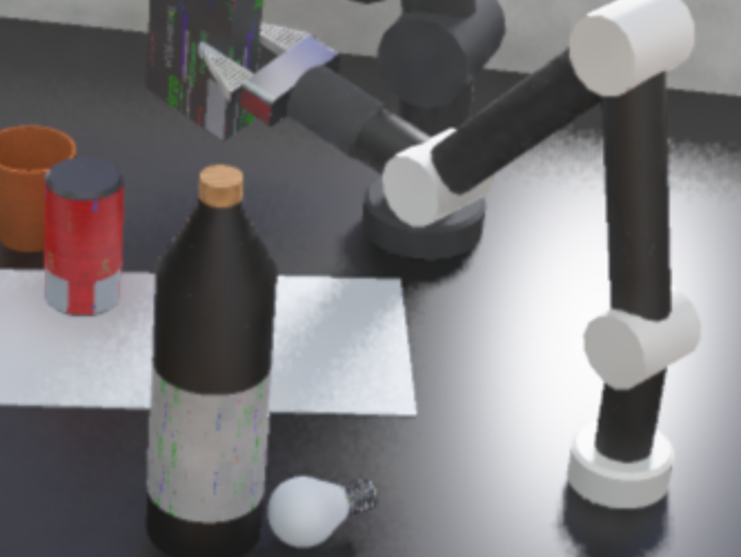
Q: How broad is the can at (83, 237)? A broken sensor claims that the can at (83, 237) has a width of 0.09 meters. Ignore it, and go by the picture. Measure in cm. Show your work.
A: Depth ≈ 225.2 cm
Edge pixels: (45, 237), (121, 237)
Apparent size = 121 − 45 = 76 px
Focal length ≈ 2700 px
True size = depth × apparent size ÷ focal length = 225.2 × 76 ÷ 2700 = 6.3 cm
